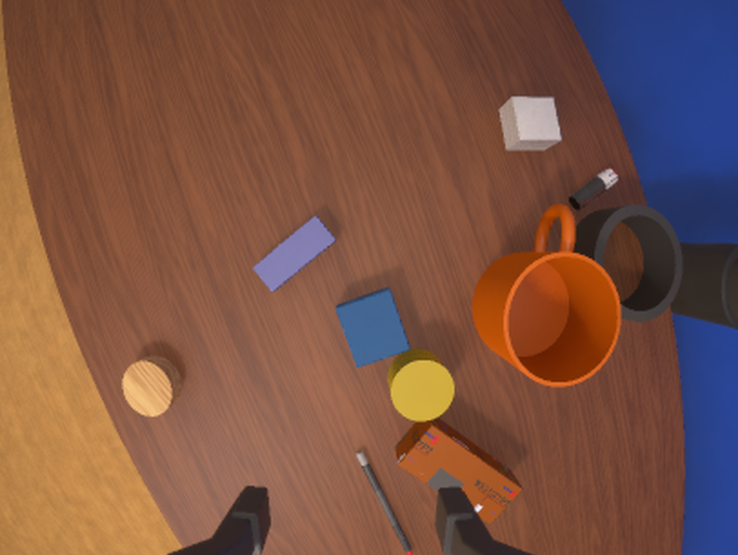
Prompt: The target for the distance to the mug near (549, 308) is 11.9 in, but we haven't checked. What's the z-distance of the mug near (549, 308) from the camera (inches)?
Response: The mug near (549, 308) sits about 13.4 in away.

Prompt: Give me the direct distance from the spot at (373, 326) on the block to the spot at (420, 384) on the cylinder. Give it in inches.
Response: My estimate is 2.2 in.

